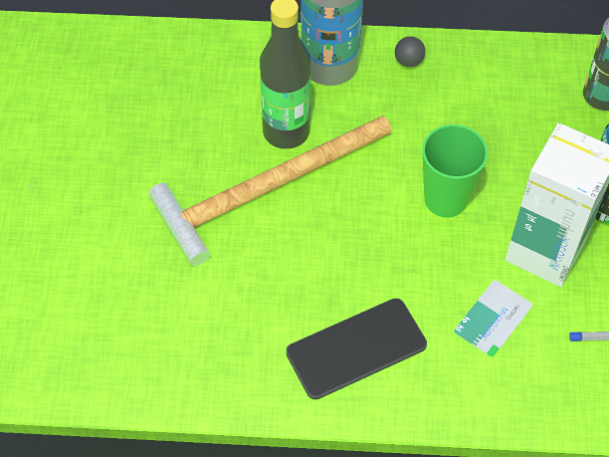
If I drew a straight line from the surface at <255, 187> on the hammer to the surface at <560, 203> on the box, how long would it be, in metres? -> 0.37m.
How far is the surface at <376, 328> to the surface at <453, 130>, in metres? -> 0.25m.
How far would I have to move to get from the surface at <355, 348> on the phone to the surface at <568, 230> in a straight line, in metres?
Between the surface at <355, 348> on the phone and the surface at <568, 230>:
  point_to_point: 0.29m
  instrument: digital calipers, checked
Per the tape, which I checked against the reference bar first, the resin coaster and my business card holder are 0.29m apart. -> 0.29m.
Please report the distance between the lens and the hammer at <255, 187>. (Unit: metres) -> 1.6m.
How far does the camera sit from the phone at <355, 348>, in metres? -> 1.5m.
